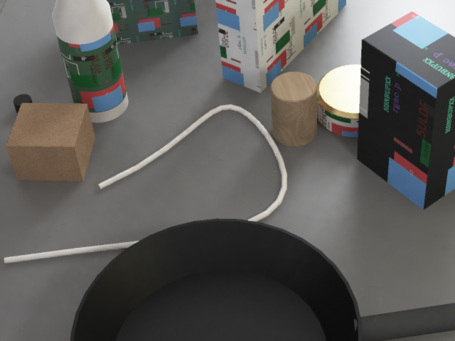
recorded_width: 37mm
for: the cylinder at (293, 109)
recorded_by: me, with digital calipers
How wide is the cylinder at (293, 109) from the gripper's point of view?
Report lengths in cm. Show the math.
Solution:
Real span ≈ 3.7 cm (your figure)
No estimate is needed, so the answer is 3.7 cm.
